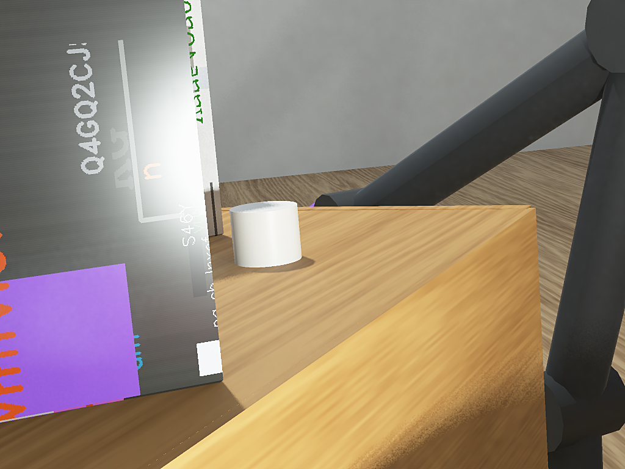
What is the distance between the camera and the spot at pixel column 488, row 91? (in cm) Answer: 334
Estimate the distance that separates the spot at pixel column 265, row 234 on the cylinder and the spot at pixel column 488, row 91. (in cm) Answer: 297
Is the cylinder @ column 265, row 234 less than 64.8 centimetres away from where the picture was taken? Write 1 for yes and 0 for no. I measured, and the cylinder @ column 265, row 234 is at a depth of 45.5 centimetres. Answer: 1
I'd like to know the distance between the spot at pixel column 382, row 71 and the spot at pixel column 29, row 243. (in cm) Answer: 304.9
